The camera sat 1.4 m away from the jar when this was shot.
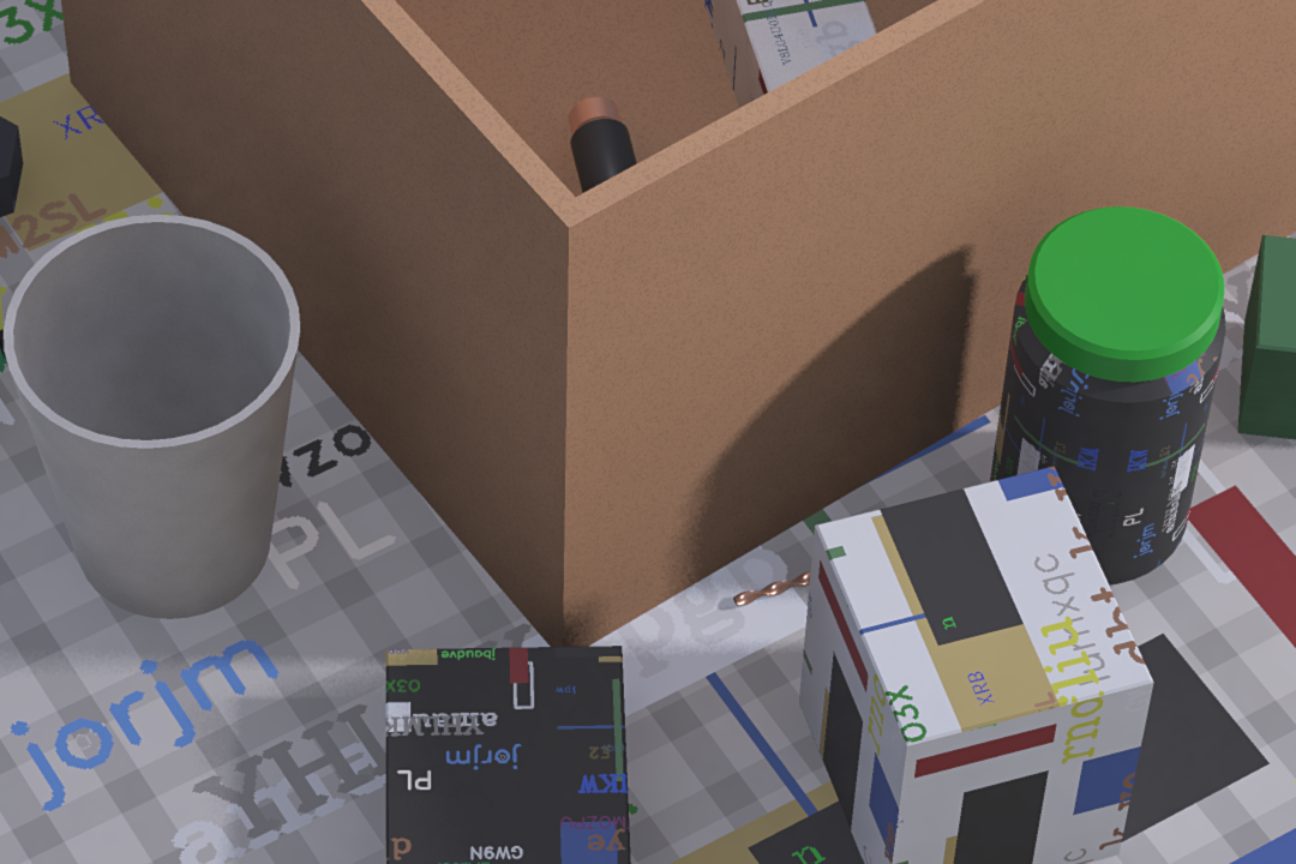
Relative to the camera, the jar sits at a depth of 1.4 m.
